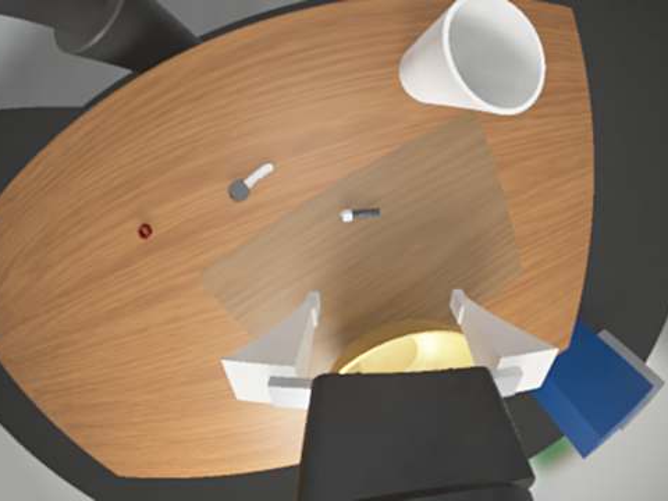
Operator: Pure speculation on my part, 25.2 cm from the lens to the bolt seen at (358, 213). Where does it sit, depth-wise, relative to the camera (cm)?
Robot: 25.1 cm.
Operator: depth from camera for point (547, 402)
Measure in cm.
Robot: 117.9 cm.
